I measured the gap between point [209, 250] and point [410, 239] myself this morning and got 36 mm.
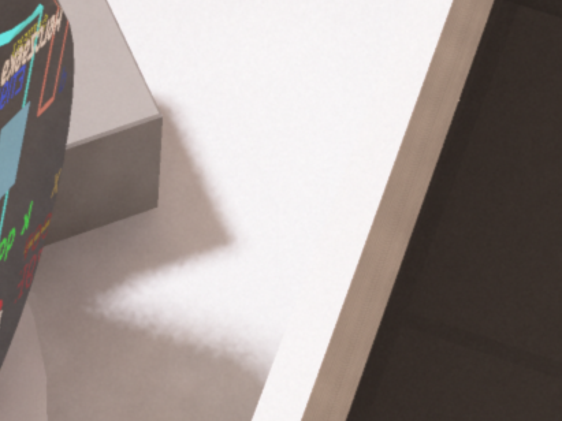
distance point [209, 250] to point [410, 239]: 36 mm
